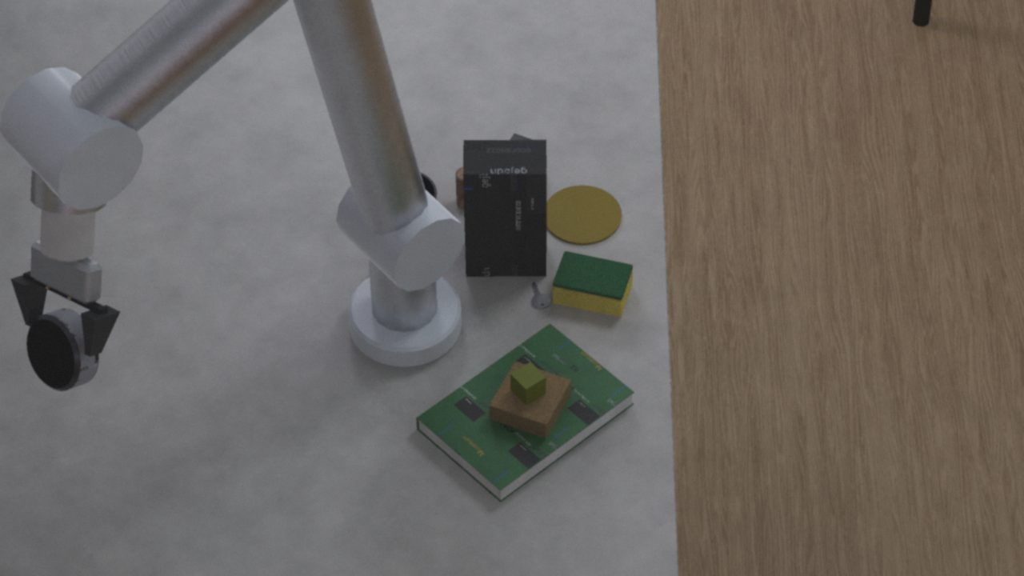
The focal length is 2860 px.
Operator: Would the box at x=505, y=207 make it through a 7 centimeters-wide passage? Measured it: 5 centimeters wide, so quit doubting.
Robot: Yes
